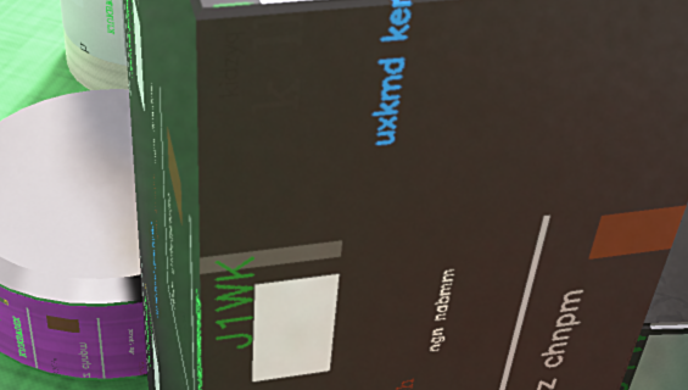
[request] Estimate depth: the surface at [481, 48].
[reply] Close to 0.111 m.
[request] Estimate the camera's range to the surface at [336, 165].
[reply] Roughly 0.116 m from the viewpoint.
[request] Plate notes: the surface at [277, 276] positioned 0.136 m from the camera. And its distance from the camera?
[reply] Based on your figure, 0.136 m.
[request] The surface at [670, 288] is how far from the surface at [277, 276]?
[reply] 0.179 m
